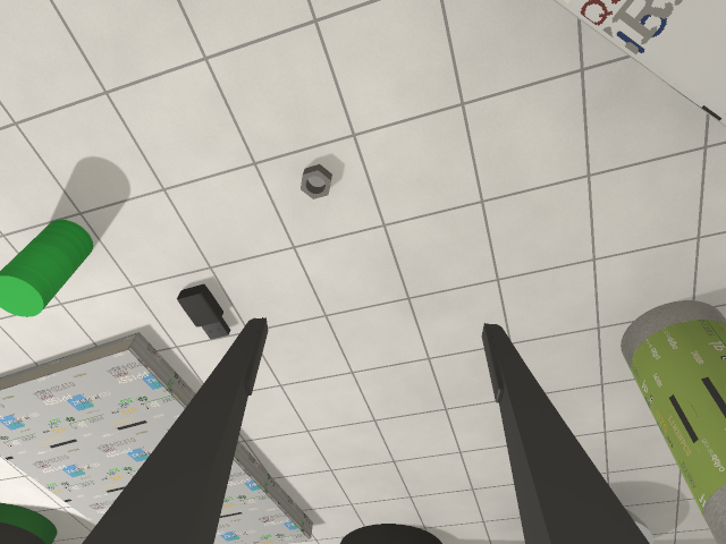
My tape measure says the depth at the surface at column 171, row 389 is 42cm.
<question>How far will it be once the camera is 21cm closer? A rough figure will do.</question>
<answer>It works out to 21cm.</answer>
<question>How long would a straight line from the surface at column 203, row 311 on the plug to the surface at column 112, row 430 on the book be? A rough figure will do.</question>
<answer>17cm</answer>
